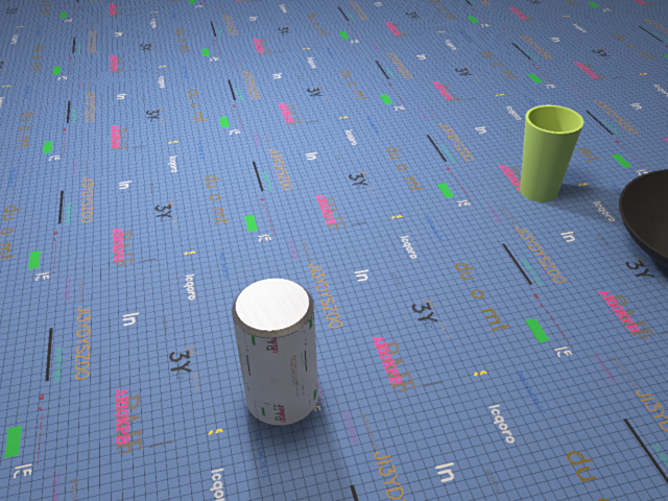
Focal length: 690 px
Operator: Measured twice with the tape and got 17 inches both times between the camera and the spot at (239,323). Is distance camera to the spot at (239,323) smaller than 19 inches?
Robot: yes
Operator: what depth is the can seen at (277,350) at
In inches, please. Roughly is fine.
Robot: 17 inches
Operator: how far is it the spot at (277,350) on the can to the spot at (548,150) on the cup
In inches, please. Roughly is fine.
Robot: 14 inches
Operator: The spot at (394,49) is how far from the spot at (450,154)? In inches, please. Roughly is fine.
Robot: 11 inches
